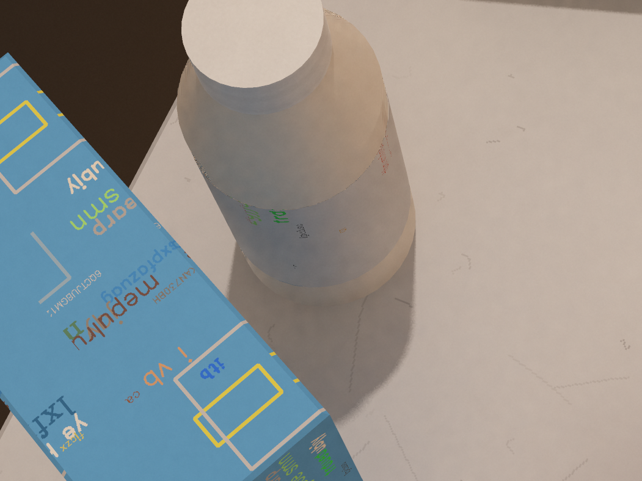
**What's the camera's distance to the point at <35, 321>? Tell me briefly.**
0.29 meters, roughly.

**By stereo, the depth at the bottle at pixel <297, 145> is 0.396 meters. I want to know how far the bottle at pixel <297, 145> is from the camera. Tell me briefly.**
You said it's 0.396 meters.

